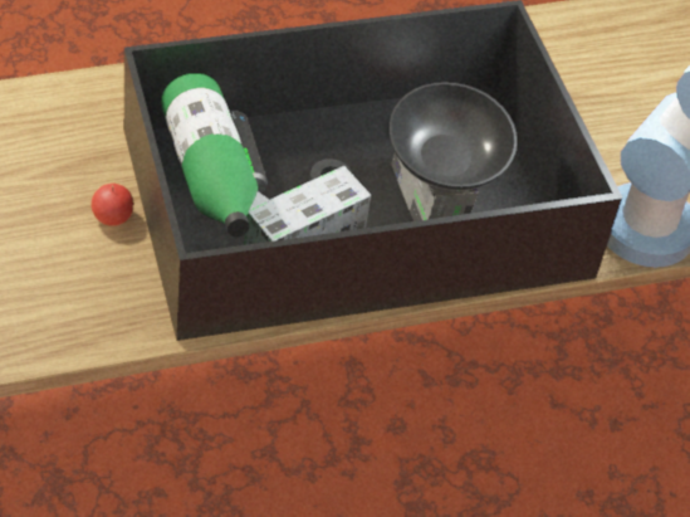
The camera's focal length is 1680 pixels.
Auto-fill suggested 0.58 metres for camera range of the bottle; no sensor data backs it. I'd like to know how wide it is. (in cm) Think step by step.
Distance from the camera ~ 228.2 cm
Endpoints: (183, 167), (240, 144)
Size in the image = sqrt((240 - 183)**2 + (167 - 144)**2) = 61 px
Real size = distance from the camera * size in the image / focal length = 228.2 * 61 / 1680 = 8.3 cm
